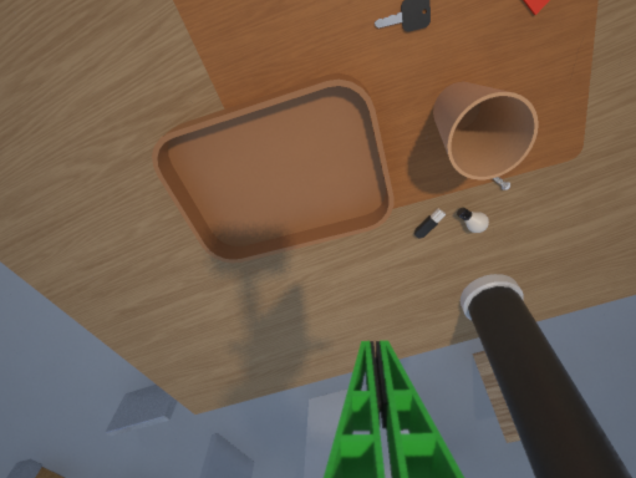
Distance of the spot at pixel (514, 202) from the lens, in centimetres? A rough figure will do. The distance between the lens and the spot at pixel (514, 202) is 46 centimetres.
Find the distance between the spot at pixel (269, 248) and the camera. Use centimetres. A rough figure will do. The spot at pixel (269, 248) sits 48 centimetres from the camera.
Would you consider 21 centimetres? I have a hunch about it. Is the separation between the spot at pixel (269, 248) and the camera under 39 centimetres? no
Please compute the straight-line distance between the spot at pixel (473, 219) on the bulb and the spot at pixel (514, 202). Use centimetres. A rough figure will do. The direct distance between the spot at pixel (473, 219) on the bulb and the spot at pixel (514, 202) works out to 6 centimetres.
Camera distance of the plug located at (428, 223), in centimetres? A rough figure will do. The distance from the camera to the plug located at (428, 223) is 47 centimetres.
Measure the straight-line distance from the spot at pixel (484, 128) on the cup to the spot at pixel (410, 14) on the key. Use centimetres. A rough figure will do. Measured in 3D, the distance from the spot at pixel (484, 128) on the cup to the spot at pixel (410, 14) on the key is 14 centimetres.
